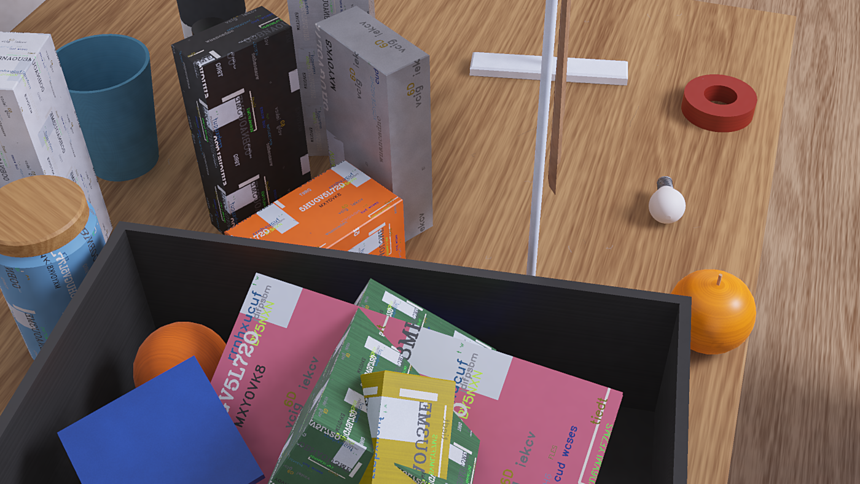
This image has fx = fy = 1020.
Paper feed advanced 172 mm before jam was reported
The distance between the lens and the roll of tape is 970 mm.
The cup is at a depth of 877 mm.
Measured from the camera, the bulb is 869 mm away.
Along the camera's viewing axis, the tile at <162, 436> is 609 mm out.
